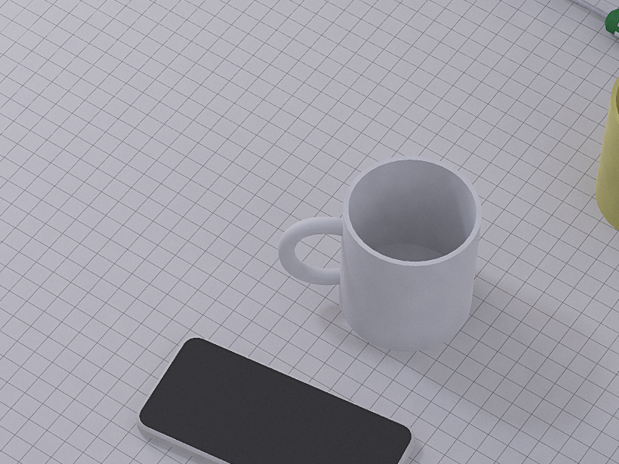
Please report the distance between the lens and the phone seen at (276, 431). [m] 1.54 m.
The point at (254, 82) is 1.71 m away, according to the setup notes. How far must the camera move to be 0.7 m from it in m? 1.01 m.
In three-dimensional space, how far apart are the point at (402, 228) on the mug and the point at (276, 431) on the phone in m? 0.16 m.
